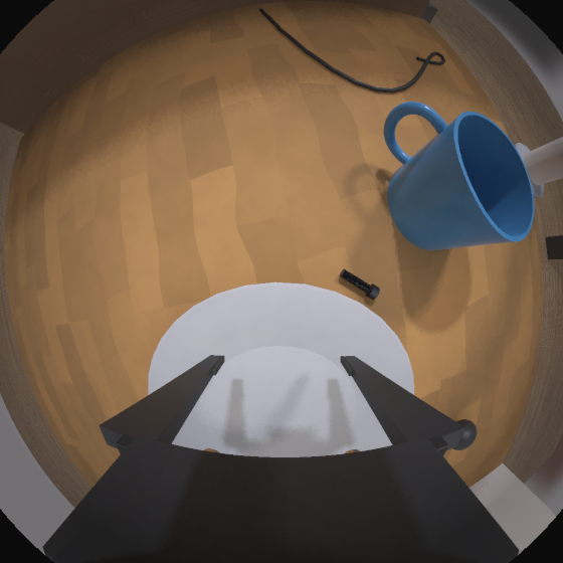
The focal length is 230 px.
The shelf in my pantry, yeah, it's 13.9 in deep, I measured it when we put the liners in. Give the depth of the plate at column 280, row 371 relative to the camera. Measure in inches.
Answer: about 7.4 in
